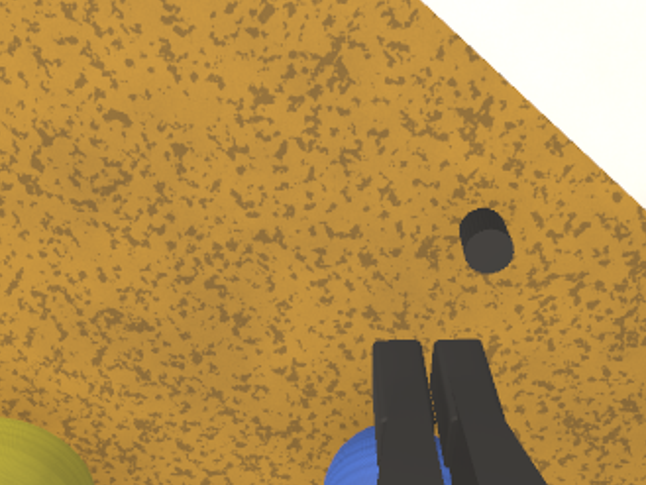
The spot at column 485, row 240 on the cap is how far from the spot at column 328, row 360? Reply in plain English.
Taking depth into account, the spot at column 485, row 240 on the cap and the spot at column 328, row 360 are 8.4 cm apart.

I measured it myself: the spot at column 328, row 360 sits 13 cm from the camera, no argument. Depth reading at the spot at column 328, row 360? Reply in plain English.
In camera coordinates, the spot at column 328, row 360 has a depth of 13 cm.

